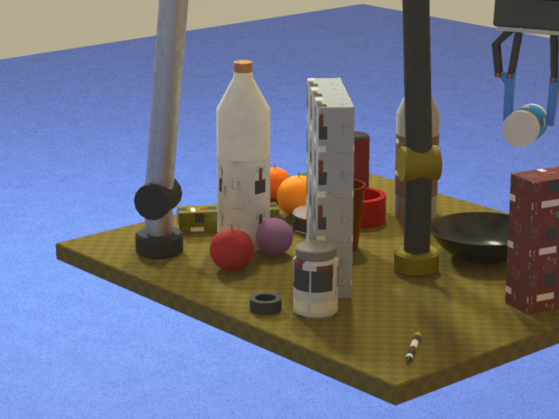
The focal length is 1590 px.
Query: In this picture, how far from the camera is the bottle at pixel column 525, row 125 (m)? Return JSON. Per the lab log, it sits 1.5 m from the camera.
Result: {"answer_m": 1.5}
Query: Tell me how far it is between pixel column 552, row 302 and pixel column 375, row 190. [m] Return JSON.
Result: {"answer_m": 0.41}
